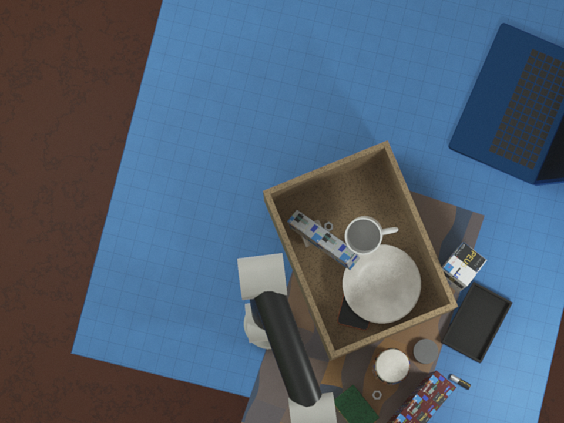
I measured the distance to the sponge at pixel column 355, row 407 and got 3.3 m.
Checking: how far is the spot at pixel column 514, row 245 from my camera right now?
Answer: About 3.4 m
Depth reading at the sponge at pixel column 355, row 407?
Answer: 3.3 m
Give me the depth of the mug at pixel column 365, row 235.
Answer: About 3.3 m
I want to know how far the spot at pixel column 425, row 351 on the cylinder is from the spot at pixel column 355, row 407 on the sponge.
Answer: About 0.2 m
